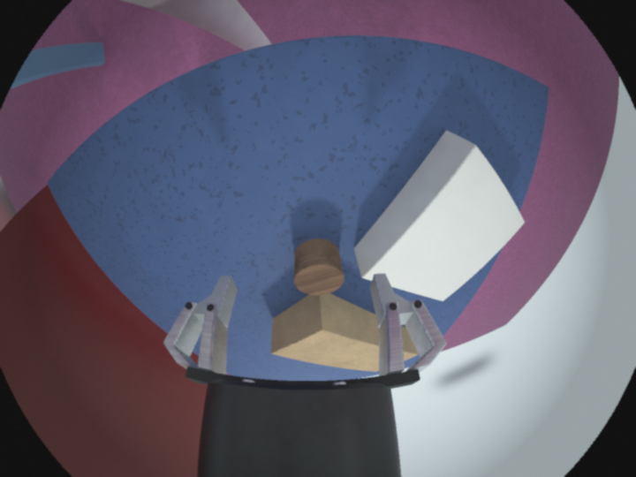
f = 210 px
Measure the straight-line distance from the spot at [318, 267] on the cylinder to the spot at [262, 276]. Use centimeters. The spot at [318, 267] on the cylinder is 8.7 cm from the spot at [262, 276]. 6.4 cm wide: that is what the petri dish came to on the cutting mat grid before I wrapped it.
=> 8.7
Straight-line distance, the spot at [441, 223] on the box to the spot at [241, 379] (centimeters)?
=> 17.2
